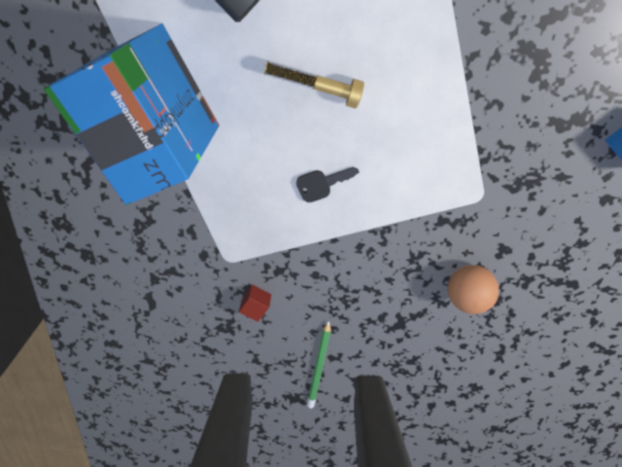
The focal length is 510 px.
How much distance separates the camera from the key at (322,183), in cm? Roughly 39.3 centimeters
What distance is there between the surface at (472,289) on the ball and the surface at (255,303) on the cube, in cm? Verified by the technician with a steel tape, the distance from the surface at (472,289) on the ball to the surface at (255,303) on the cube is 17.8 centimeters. 17.8 centimeters
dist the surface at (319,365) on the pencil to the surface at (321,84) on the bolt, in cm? Roughly 26.9 centimeters
